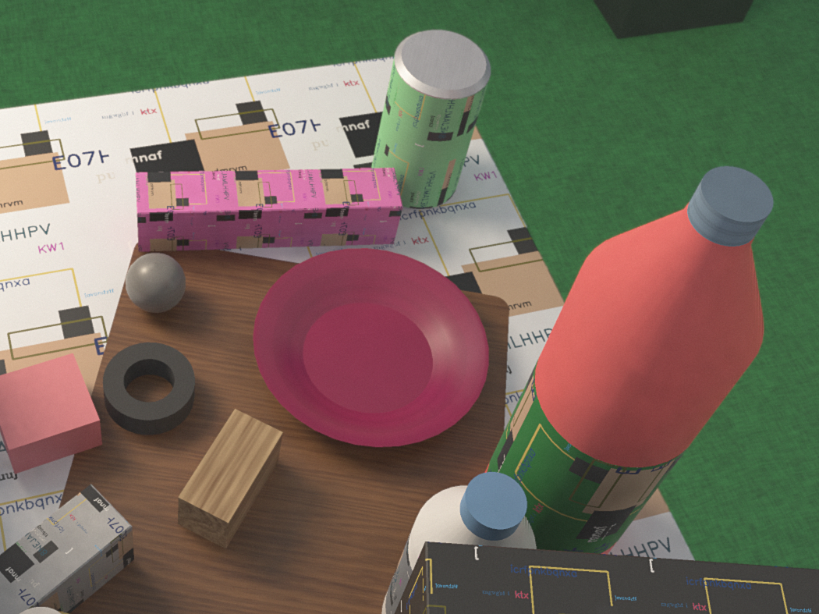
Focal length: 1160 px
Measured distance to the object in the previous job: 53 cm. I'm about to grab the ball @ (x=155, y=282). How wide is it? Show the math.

Depth ≈ 76.2 cm
Edges: (125, 282), (185, 282)
Size in the image = 185 - 125 = 60 px
Physical size = depth * size in the image / focal length = 76.2 * 60 / 1160 = 3.9 cm
